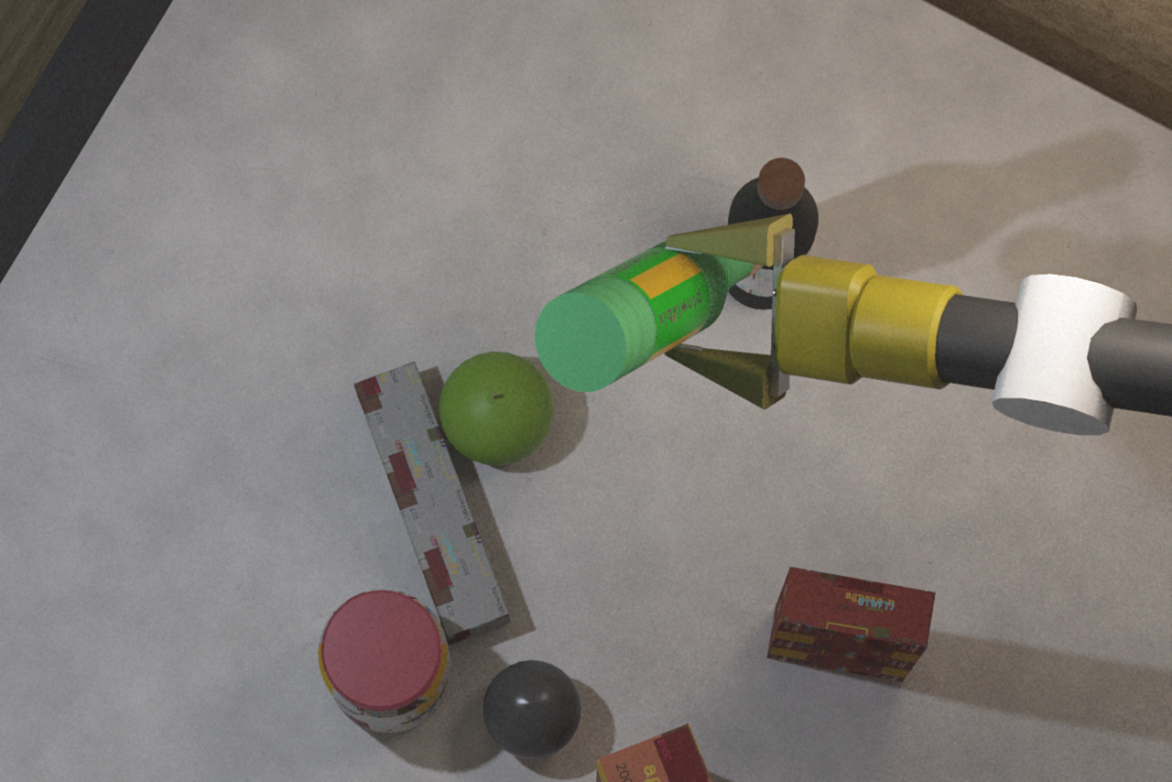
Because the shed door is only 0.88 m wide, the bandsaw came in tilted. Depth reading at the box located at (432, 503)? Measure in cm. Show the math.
True size ≈ 4.4 cm
Opposite edges: (401, 514), (462, 491)
Size in pixels = sqrt((462 - 401)^2 + (514 - 491)^2) = 65 px
Focal length ≈ 3420 px
Distance from the camera = focal length * true size / size in pixels = 3420 * 4.4 / 65 = 231.5 cm
